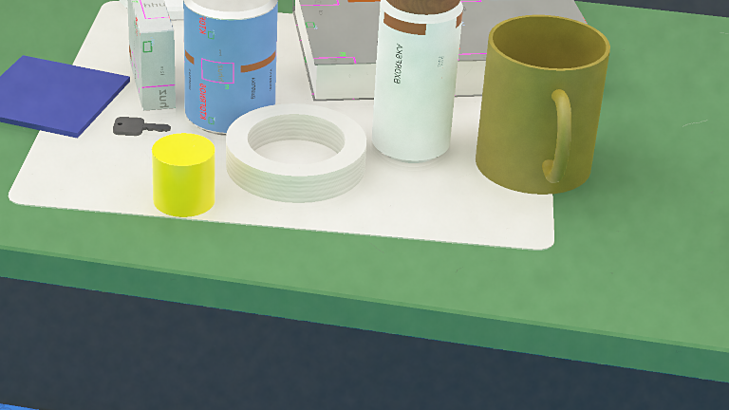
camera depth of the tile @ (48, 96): 1271 mm.
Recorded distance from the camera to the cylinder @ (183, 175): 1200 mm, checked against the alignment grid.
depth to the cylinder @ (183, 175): 1200 mm.
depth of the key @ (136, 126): 1328 mm.
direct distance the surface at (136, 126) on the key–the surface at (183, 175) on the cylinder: 147 mm.
